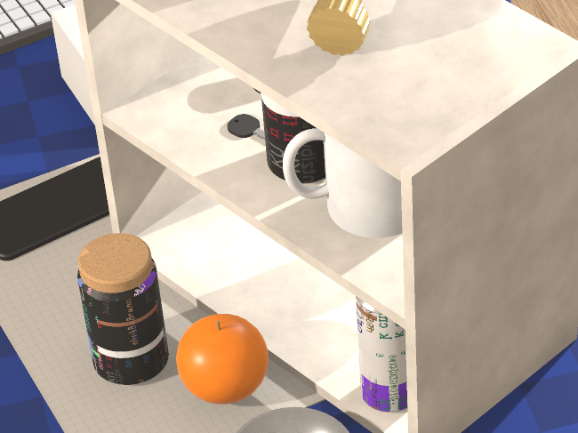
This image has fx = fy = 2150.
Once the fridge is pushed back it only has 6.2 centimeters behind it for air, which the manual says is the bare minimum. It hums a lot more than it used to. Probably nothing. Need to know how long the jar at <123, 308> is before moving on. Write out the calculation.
Distance ≈ 192.1 cm
Endpoints: (110, 233), (135, 383)
Size in the image = √((135 − 110)² + (383 − 233)²) = 152 px
Physical size = distance × size in the image ÷ focal length = 192.1 × 152 ÷ 2150 = 13.6 cm
